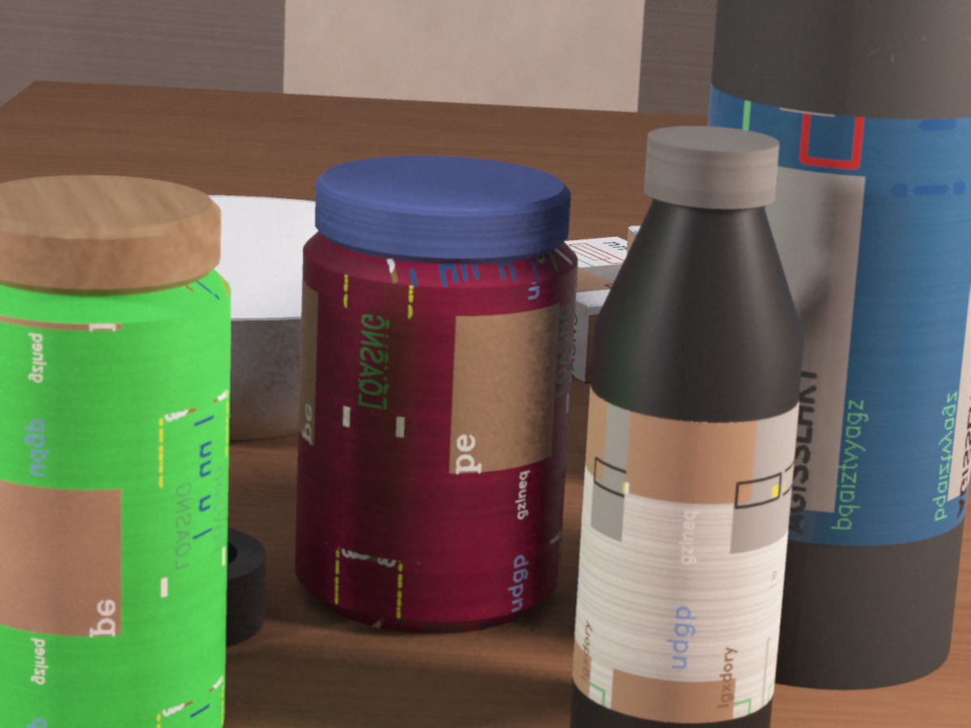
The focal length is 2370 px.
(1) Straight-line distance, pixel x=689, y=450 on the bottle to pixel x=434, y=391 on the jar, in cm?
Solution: 9.7 cm.
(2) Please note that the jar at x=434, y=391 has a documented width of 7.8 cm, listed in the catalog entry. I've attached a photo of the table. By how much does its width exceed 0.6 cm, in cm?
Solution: 7.2 cm.
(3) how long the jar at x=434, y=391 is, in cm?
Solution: 14.1 cm.
